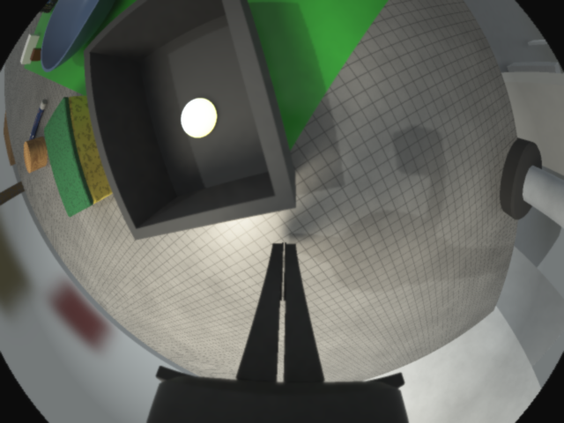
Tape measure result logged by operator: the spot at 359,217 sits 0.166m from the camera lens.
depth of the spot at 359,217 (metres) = 0.166
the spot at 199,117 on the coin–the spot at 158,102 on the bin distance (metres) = 0.048
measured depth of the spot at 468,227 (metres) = 0.162
